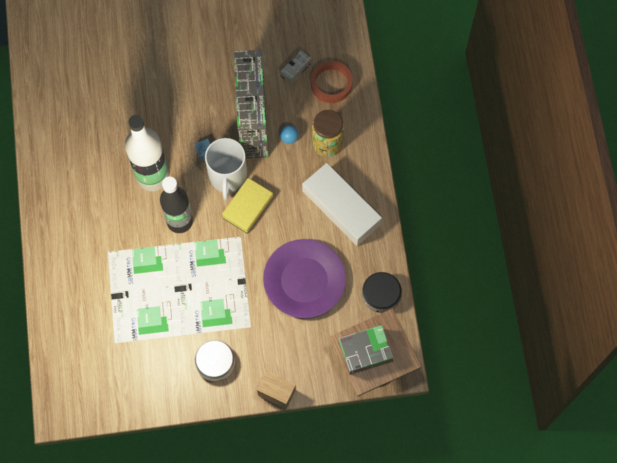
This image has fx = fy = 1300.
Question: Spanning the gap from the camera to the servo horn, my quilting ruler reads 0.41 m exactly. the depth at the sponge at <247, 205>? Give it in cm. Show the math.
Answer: Physical size ≈ 10.9 cm
Endpoints: (234, 225), (261, 186)
Size in the image = √((261 − 234)² + (225 − 186)²) = 47 px
Distance from the camera = focal length × physical size / size in the image = 1300 × 10.9 / 47 = 301.5 cm
